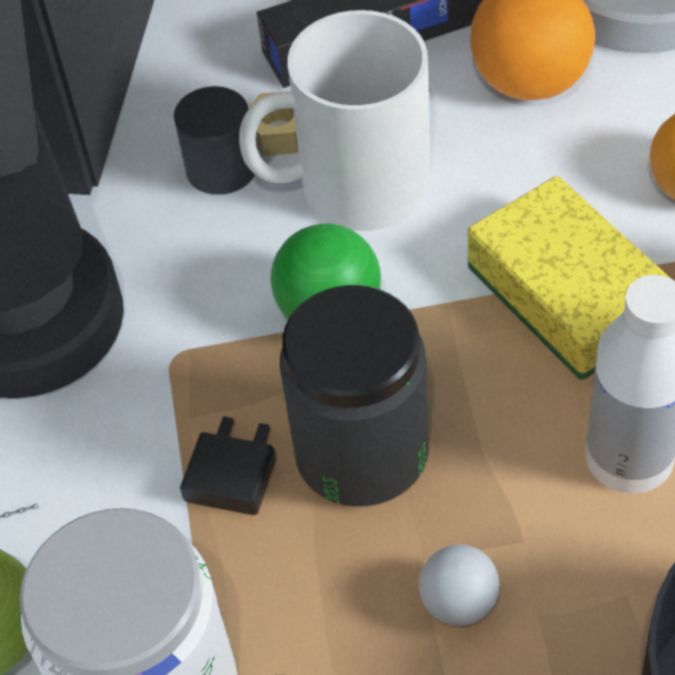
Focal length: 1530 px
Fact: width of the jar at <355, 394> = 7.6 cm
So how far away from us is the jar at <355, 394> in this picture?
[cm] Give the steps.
Actual size = 7.6 cm (as stated)
Edge pixels: (285, 398), (426, 392)
Size in pixels = √((426 − 285)² + (398 − 392)²) = 141 px
Distance = focal length × actual size / size in pixels = 1530 × 7.6 / 141 = 82.5 cm
